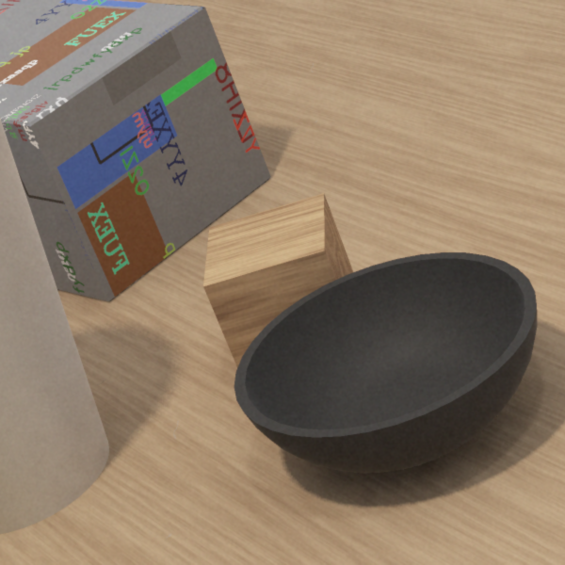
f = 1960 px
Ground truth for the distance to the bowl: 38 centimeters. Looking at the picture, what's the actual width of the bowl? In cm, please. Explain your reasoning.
Distance from the camera = 38.0 cm (your figure)
Edge pixels: (249, 418), (536, 314)
Apparent size = sqrt((536 - 249)**2 + (418 - 314)**2) = 305 px
Actual size = distance from the camera * apparent size / focal length = 38.0 * 305 / 1960 = 5.9 cm
